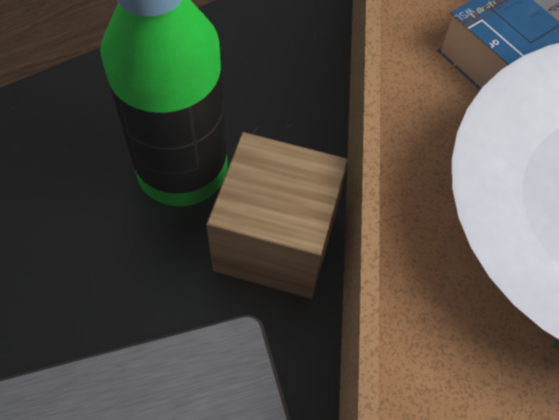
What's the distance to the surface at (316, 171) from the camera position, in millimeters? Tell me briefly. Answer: Roughly 344 millimetres from the viewpoint.
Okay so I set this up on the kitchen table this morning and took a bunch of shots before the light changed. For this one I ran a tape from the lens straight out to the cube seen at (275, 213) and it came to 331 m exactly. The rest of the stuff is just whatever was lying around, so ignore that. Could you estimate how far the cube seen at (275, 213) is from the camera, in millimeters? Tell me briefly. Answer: That 331 m doesn't fit this picture. I'd estimate 331 millimetres.
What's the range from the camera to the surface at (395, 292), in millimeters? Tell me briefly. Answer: It's 373 millimetres away.
